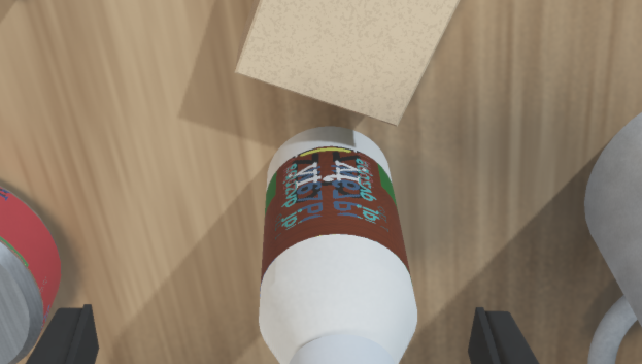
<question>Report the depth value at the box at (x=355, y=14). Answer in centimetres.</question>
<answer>23.1 centimeters</answer>
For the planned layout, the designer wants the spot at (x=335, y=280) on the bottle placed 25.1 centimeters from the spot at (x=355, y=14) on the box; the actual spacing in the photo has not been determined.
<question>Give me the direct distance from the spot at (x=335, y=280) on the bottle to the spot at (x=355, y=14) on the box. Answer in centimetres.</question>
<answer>8 centimeters</answer>
